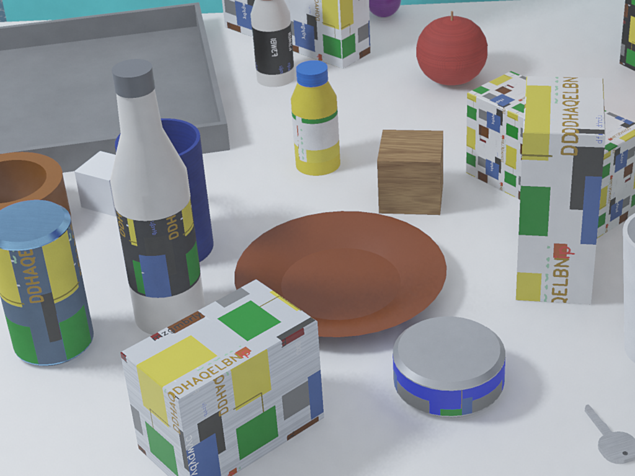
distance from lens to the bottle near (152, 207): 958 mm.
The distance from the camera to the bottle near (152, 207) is 958 mm.
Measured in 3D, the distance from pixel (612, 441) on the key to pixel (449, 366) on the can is 129 mm.
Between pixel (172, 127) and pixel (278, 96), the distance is 280 mm.
